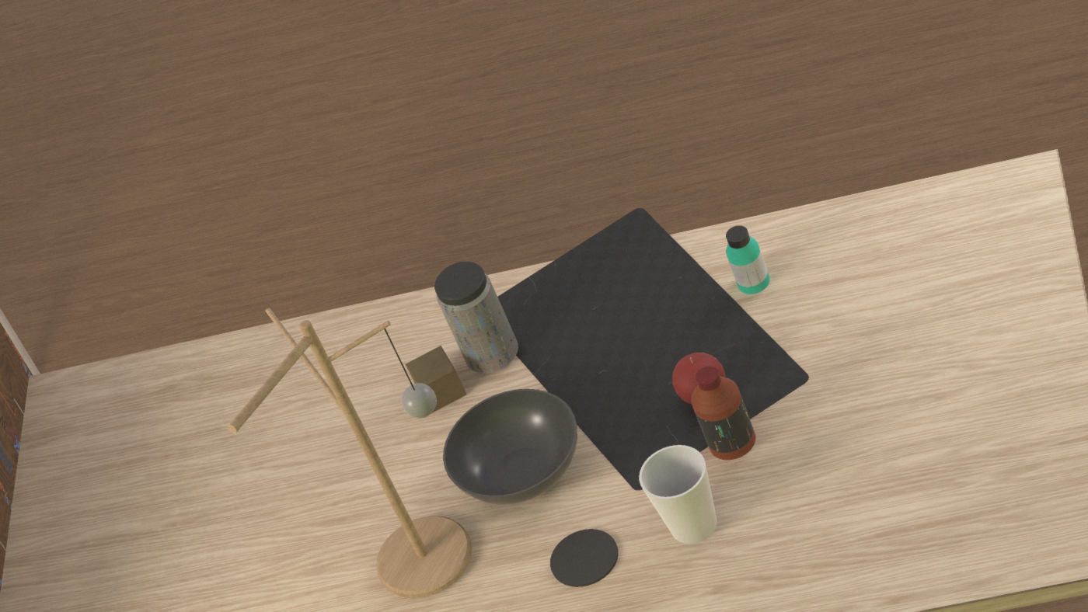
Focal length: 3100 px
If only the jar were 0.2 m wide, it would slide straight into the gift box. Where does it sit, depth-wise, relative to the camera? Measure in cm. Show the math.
Physical size ≈ 7.3 cm
Edges: (450, 328), (500, 306)
Size in the image = √((500 − 450)² + (328 − 306)²) = 55 px
Distance = focal length × physical size ÷ size in the image = 3100 × 7.3 ÷ 55 = 411.5 cm
